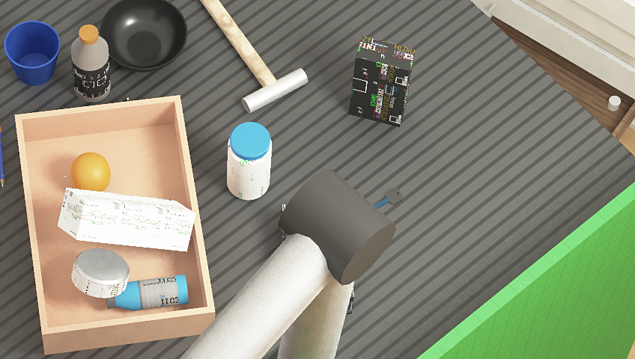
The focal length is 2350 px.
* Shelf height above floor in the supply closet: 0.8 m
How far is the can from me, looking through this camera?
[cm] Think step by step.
True size ≈ 8.3 cm
Edge pixels: (73, 266), (127, 280)
Size in the image = √((127 - 73)² + (280 - 266)²) = 56 px
Distance = focal length × true size / size in the image = 2350 × 8.3 / 56 = 348.3 cm
